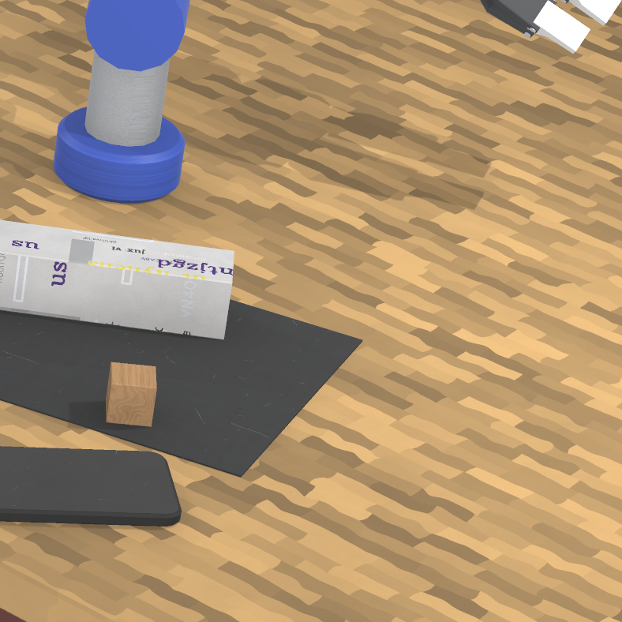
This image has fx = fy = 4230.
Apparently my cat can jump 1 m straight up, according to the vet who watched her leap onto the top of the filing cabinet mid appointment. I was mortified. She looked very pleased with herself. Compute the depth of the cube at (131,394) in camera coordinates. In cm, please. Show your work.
Actual size ≈ 2.9 cm
Edge pixels: (106, 392), (155, 396)
Size in pixels = √((155 - 106)² + (396 - 392)²) = 49 px
Distance = focal length · actual size / size in pixels = 4230 · 2.9 / 49 = 250.3 cm
